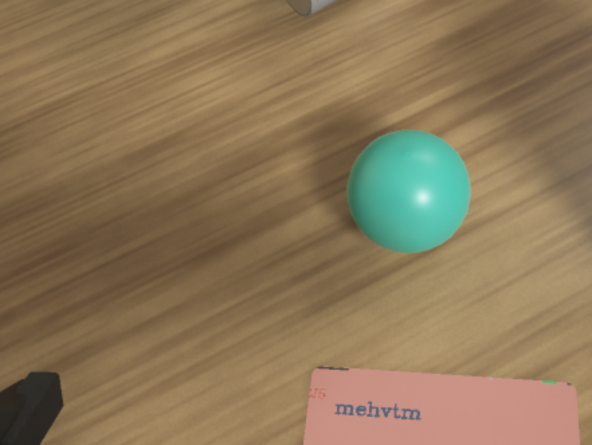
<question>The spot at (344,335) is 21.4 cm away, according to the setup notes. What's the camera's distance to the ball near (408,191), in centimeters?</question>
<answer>19.8 cm</answer>
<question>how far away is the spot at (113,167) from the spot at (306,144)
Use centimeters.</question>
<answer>6.4 cm</answer>
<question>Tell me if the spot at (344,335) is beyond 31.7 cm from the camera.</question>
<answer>no</answer>
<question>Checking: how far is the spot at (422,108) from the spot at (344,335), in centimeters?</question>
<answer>8.5 cm</answer>
